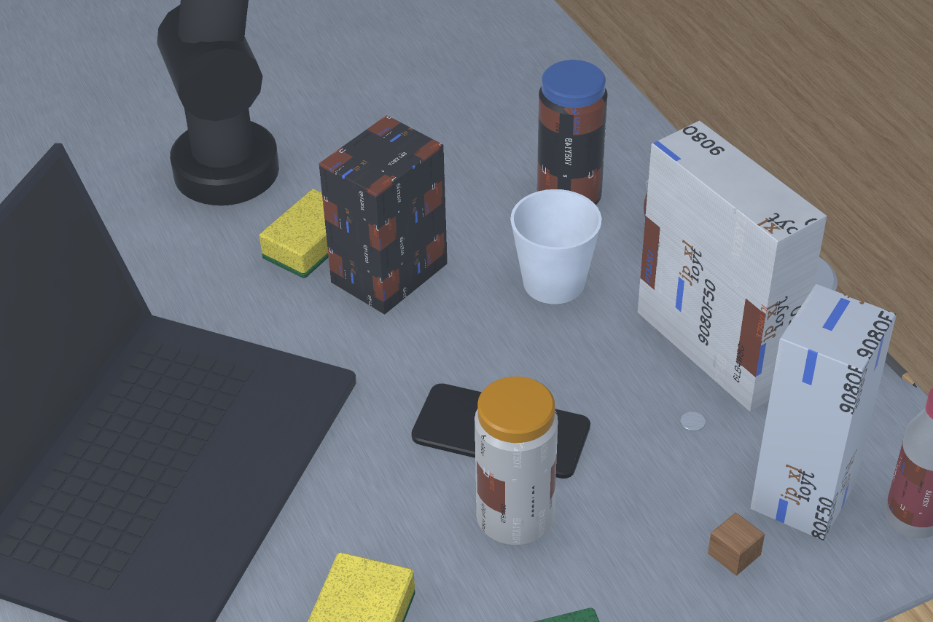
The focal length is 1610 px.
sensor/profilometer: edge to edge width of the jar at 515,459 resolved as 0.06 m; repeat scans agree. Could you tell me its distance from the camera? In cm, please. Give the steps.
Actual size = 6.0 cm (your figure)
Edges: (475, 460), (555, 460)
Size in the image = 555 - 475 = 80 px
Distance from the camera = focal length * actual size / size in the image = 1610 * 6.0 / 80 = 120.8 cm
